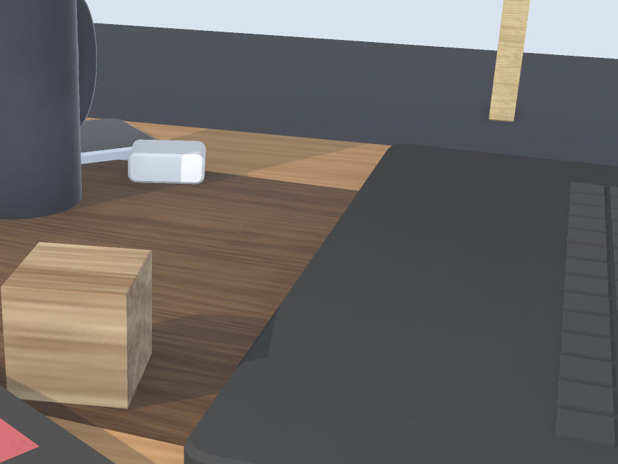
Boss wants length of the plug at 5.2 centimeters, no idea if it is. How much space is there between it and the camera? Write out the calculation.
Physical size ≈ 4.0 cm
Endpoints: (128, 160), (205, 162)
Size in pixels = √((205 - 128)² + (162 - 160)²) = 77 px
Focal length ≈ 1030 px
Depth = focal length · physical size / size in pixels = 1030 · 4.0 / 77 = 53.5 cm
